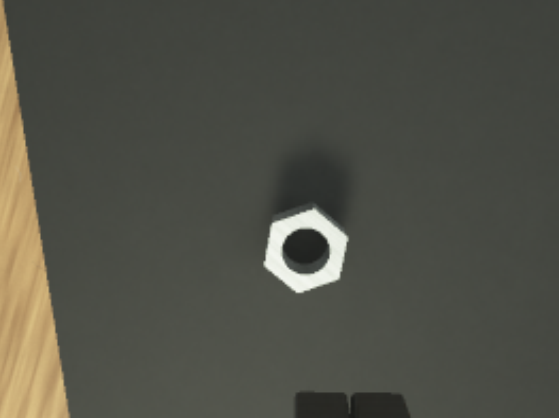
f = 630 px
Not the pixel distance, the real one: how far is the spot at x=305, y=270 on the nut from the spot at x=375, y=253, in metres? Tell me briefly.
About 0.027 metres, straight-line.
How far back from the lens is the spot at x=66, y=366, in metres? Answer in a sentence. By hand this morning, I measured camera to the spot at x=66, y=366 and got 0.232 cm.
That 0.232 cm doesn't fit this picture. I'd estimate 0.232 metres.
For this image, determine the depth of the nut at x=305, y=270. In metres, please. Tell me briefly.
Around 0.216 metres.
